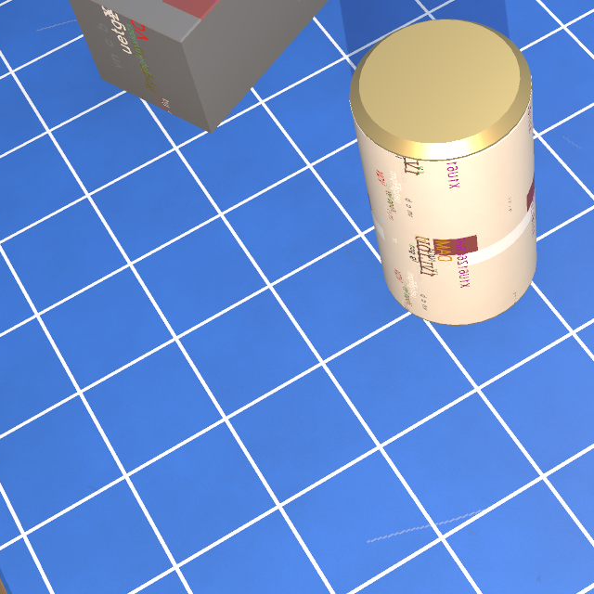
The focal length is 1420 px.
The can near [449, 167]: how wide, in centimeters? 6.4 cm
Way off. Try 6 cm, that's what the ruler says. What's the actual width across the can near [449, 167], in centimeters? 6 cm
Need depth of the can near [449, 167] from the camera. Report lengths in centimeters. 47 cm
